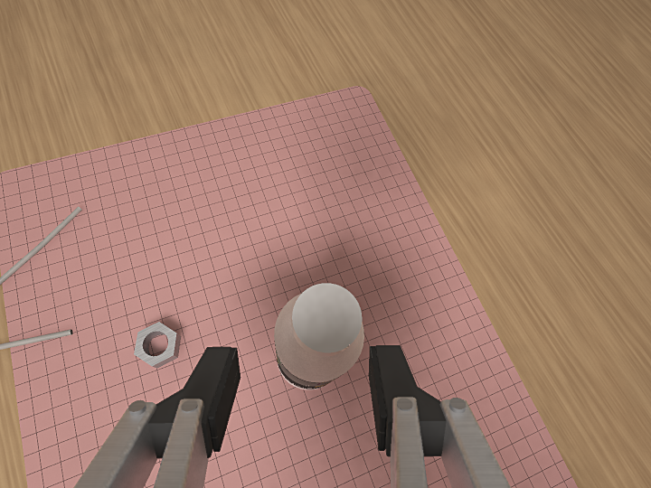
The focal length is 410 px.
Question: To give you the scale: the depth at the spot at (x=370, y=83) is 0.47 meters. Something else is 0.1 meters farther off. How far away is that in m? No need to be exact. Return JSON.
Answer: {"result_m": 0.57}

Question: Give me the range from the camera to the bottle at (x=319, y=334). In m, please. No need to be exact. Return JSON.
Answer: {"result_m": 0.2}

